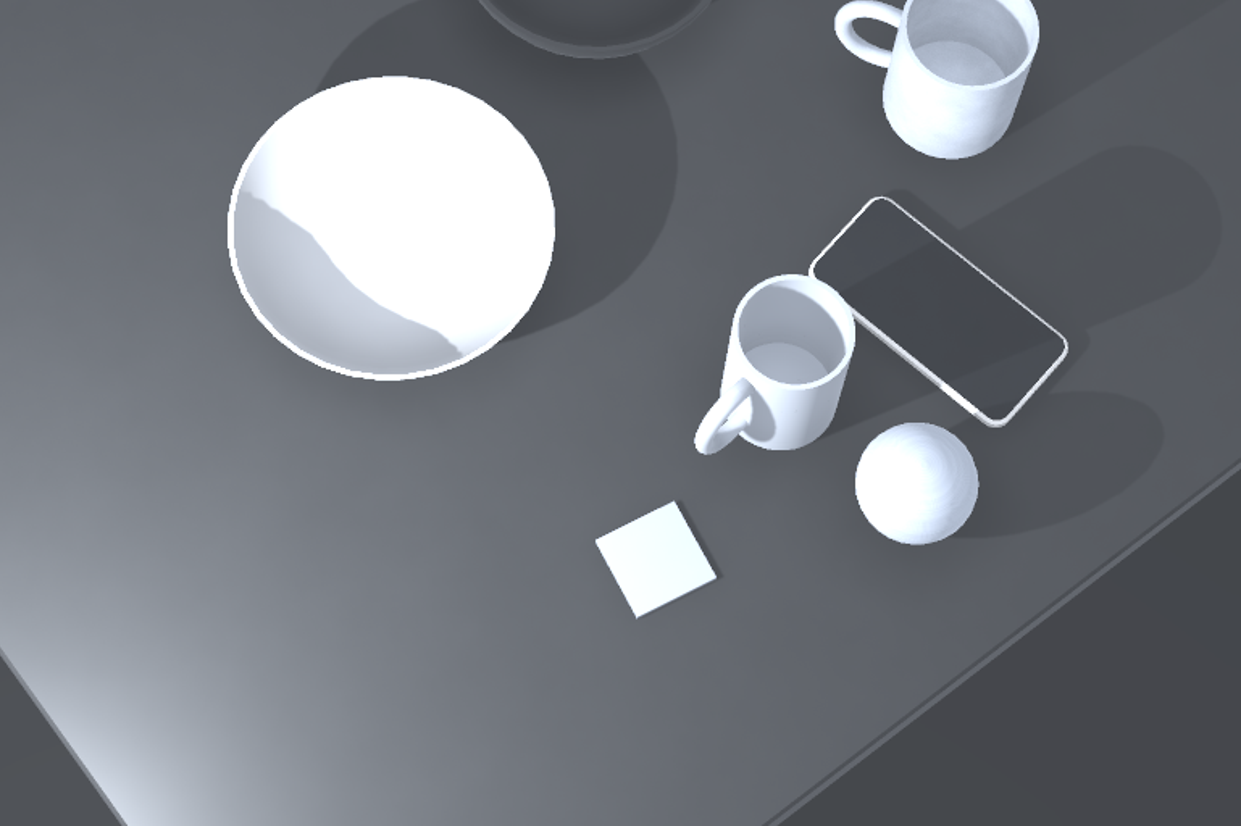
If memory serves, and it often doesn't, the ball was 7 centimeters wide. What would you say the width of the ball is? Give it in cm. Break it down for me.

Distance from the camera ≈ 172.3 cm
Edge pixels: (856, 483), (977, 483)
Span in the image = 977 - 856 = 121 px
Focal length ≈ 3180 px
Real span = distance from the camera · span in the image / focal length = 172.3 · 121 / 3180 = 6.6 cm
